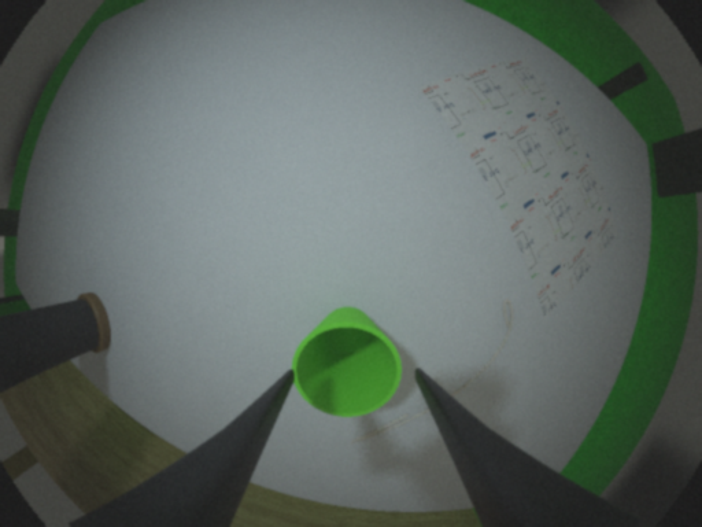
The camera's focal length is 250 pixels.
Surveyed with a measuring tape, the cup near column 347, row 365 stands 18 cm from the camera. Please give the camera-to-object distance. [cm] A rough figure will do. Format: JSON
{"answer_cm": 18}
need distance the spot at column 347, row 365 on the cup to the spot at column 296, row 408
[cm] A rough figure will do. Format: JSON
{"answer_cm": 8}
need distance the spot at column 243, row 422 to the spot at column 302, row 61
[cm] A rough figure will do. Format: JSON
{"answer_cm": 28}
